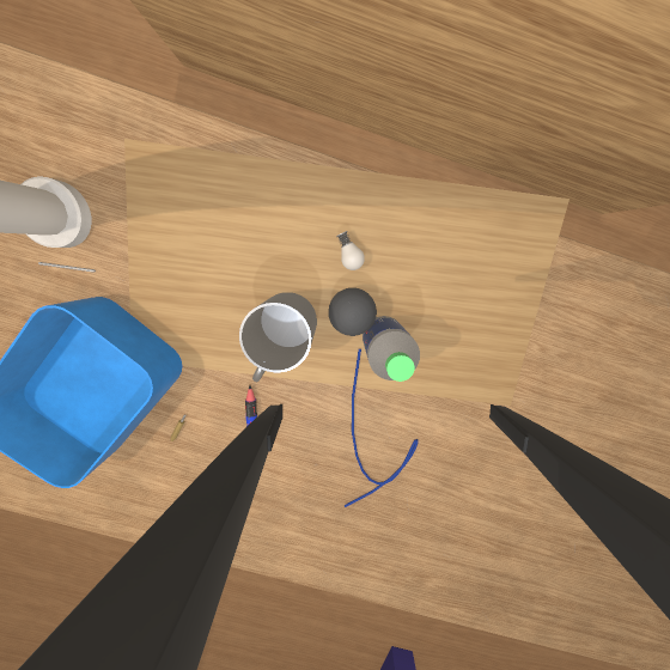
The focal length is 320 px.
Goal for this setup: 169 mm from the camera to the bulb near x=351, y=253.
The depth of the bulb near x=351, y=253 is 427 mm.
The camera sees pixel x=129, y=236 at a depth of 453 mm.
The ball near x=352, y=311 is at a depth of 410 mm.
